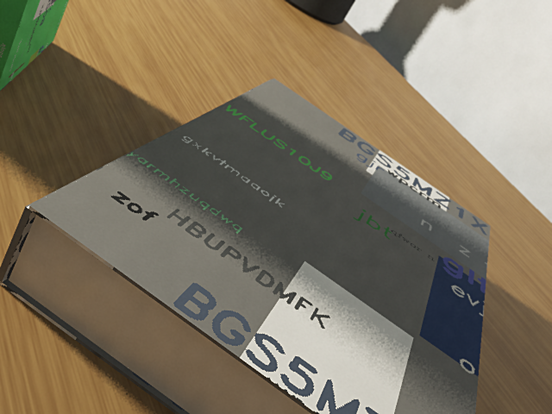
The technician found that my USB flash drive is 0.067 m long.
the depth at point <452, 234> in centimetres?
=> 28.5
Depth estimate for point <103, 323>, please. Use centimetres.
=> 17
